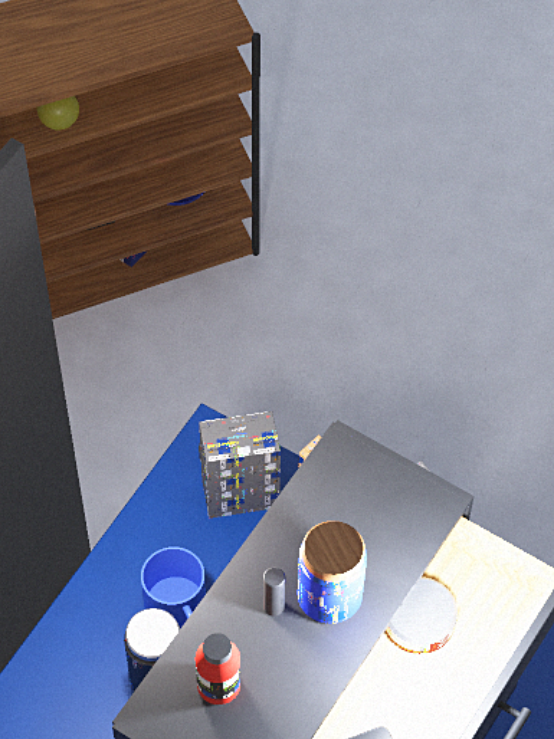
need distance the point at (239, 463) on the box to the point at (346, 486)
Around 0.43 meters.

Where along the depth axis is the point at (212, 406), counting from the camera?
3.8 meters or so.

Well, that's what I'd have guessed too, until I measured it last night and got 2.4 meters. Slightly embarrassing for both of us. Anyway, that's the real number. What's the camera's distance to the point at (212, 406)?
The camera is 2.4 meters from the point at (212, 406).

